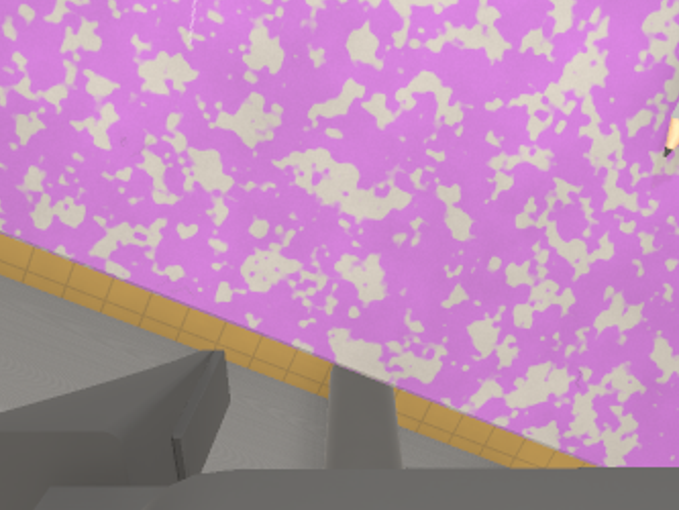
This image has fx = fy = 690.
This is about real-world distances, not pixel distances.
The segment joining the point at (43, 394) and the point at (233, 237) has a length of 0.608 m.
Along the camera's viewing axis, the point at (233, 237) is 0.248 m out.
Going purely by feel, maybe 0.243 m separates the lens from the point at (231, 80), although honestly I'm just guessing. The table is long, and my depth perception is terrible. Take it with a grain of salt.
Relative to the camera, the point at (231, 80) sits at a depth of 0.234 m.
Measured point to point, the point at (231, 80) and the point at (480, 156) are 0.088 m apart.
